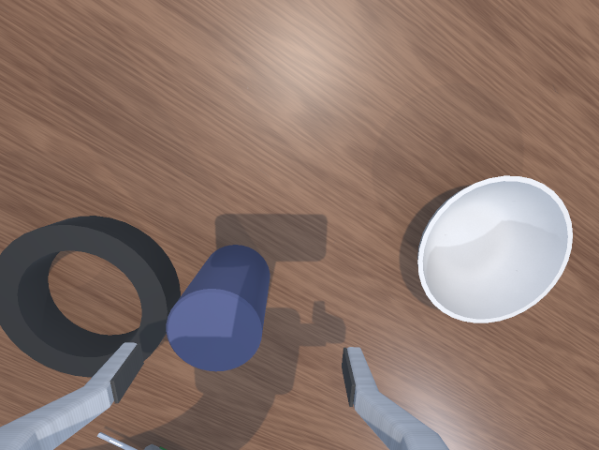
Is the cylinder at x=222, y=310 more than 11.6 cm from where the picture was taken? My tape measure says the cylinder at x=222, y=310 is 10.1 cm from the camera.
no

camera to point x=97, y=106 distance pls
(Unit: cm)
It's 12.7 cm away.

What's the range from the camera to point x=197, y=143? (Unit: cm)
13.2 cm.

